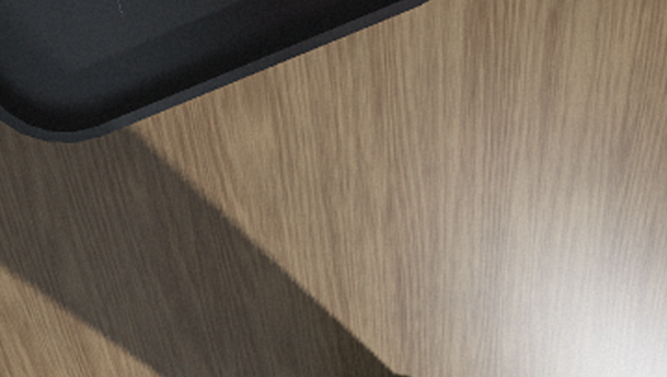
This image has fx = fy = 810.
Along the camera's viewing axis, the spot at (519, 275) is 37.8 cm out.
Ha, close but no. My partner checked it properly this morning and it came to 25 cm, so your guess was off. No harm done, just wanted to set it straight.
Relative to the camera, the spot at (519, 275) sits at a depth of 25 cm.
